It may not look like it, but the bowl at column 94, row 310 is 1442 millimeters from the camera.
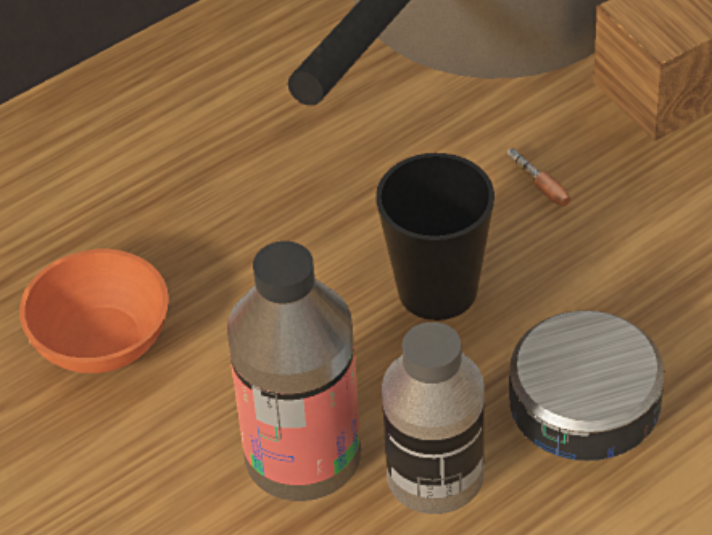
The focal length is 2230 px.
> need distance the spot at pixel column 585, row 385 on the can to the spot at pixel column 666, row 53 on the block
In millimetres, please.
around 261 millimeters
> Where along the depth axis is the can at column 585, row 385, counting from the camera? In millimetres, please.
around 1340 millimeters
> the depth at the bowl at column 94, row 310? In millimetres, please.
1442 millimeters
